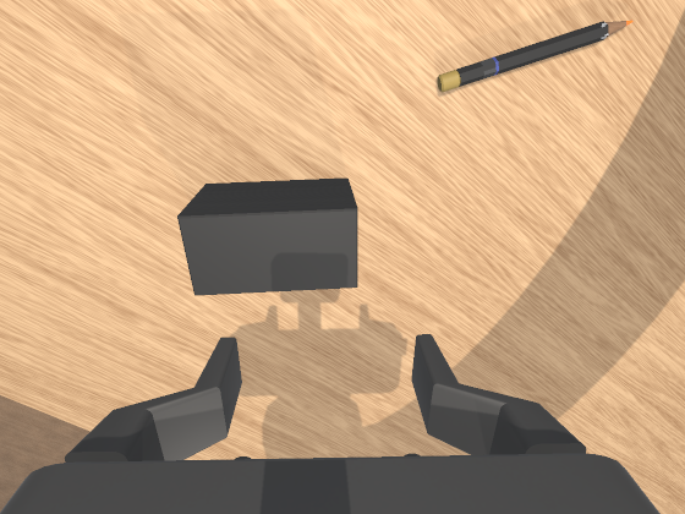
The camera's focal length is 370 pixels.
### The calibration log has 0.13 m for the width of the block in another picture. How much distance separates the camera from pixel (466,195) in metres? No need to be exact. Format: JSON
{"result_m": 0.27}

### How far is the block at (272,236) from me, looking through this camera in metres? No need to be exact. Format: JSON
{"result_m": 0.21}

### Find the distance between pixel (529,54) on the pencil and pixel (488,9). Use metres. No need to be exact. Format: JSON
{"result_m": 0.04}

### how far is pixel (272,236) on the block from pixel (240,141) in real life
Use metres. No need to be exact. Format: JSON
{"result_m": 0.08}

